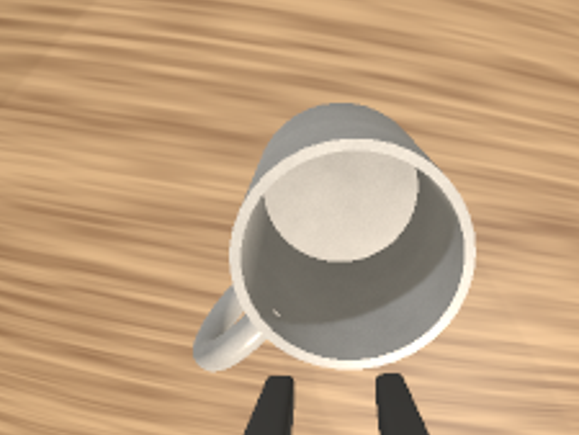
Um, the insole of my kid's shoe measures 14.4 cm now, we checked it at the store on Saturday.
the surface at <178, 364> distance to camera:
26.2 cm.
